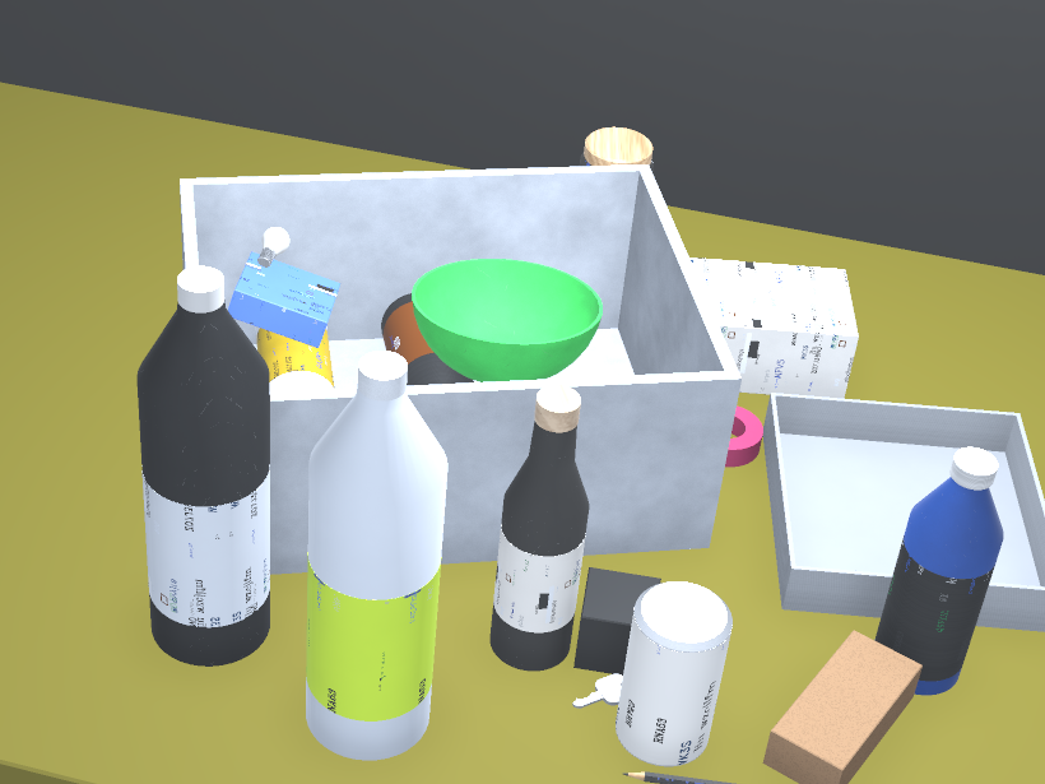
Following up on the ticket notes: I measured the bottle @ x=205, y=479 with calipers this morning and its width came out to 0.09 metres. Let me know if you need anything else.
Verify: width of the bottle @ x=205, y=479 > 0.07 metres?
yes

